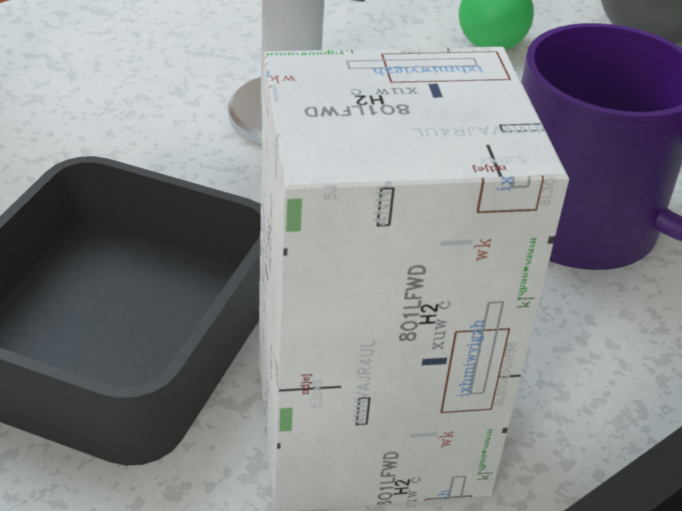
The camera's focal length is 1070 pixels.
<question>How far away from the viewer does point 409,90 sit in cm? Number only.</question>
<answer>29.7</answer>
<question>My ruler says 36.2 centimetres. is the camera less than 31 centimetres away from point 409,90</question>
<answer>no</answer>
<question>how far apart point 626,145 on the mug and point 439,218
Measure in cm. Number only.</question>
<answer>19.5</answer>
